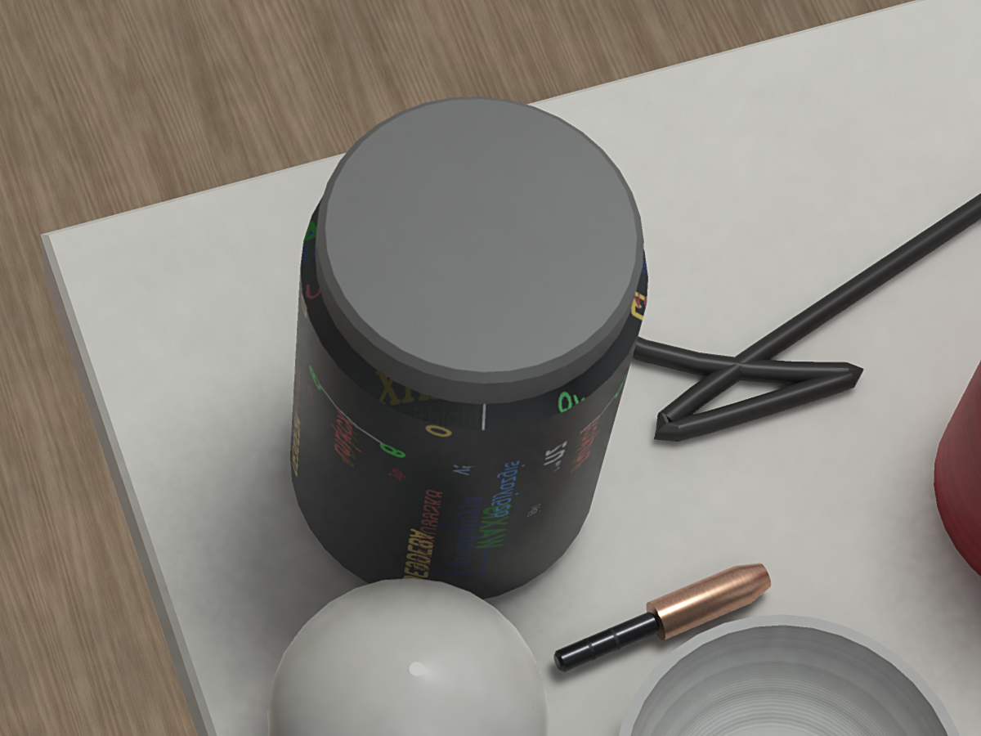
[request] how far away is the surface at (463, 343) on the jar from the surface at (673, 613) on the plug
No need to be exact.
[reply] 14 centimetres
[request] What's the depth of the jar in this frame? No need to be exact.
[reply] 69 centimetres
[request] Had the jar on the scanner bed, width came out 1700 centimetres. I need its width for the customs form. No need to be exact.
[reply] About 8 centimetres, going by the photo. Is 1700 centimetres a typo?
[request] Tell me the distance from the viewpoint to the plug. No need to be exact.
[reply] 79 centimetres
